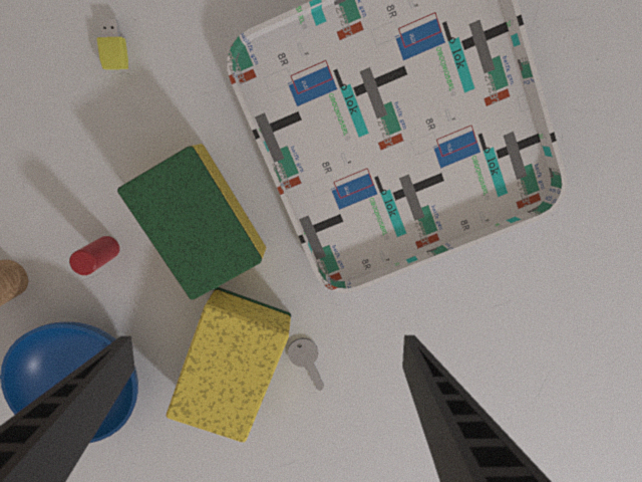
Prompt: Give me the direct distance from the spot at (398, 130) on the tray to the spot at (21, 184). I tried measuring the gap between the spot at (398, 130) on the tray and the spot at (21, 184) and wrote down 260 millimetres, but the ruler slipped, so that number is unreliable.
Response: 294 millimetres

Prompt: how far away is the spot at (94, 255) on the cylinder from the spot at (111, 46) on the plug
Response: 148 millimetres

